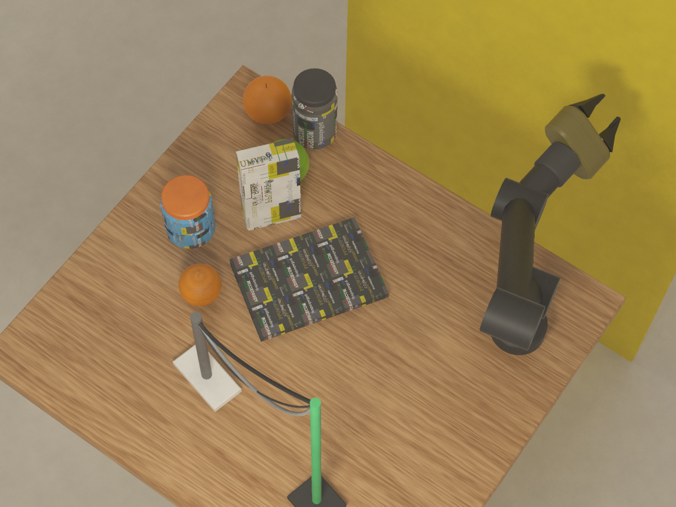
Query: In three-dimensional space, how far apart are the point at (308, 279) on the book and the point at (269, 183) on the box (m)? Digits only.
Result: 0.17
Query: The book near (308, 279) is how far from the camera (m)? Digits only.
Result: 2.3
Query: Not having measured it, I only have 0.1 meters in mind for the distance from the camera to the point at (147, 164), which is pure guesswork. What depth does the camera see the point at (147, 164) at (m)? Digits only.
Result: 3.44
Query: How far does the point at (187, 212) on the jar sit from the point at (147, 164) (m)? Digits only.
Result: 1.23
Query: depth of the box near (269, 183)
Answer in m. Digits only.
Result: 2.24
